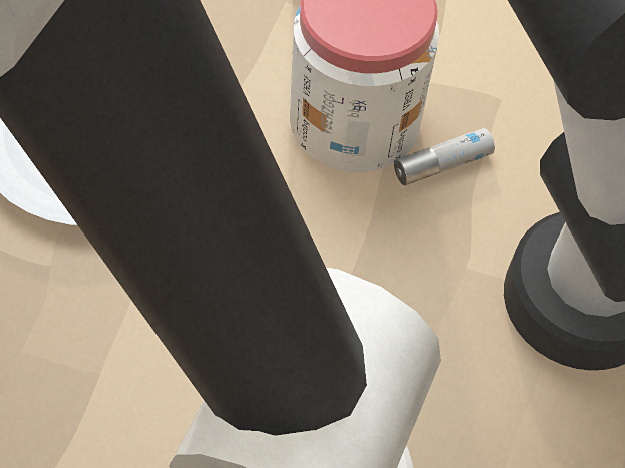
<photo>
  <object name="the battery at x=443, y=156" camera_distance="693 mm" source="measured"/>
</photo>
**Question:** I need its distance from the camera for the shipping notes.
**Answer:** 693 mm

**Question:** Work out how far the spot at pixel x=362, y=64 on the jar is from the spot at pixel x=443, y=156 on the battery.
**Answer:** 109 mm

